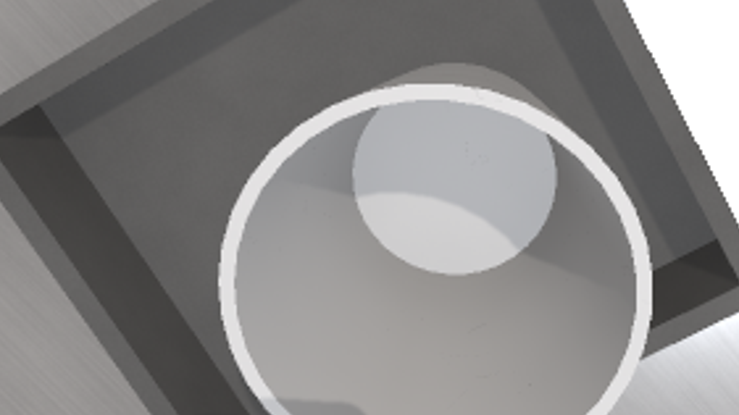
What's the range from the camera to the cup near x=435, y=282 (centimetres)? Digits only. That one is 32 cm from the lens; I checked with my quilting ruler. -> 32
